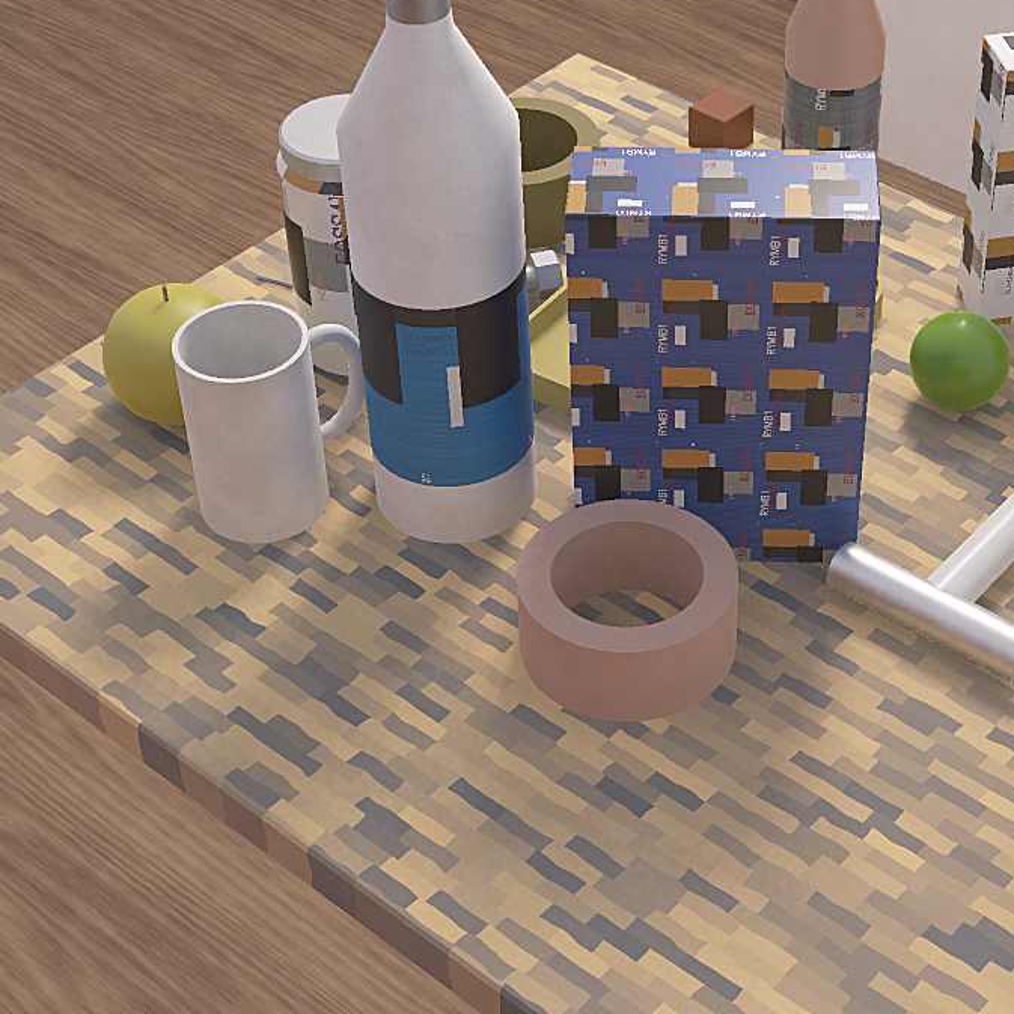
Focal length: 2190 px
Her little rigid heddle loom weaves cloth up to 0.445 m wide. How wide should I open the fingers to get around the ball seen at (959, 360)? Approx. 0.055 m
